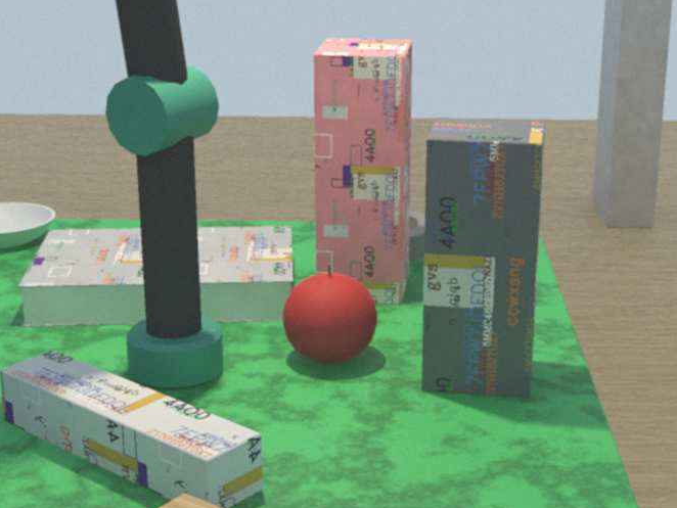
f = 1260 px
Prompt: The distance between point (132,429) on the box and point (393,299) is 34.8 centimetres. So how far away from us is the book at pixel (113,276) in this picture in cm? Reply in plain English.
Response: The camera is 102.1 centimetres from the book at pixel (113,276).

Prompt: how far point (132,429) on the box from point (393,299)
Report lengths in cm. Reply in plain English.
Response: I get 34.8 centimetres.

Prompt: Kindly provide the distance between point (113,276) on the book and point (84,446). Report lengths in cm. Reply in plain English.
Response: 24.9 centimetres

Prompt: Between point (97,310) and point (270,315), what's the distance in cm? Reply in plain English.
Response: I get 13.7 centimetres.

